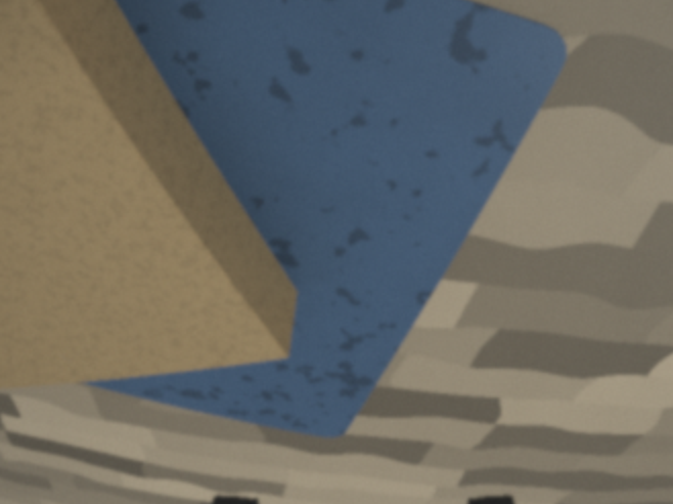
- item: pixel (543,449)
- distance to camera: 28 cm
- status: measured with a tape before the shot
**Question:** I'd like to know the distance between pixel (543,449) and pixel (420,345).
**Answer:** 9.8 cm.

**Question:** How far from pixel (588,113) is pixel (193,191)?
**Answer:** 9.3 cm.

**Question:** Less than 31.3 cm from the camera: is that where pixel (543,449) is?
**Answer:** Yes.

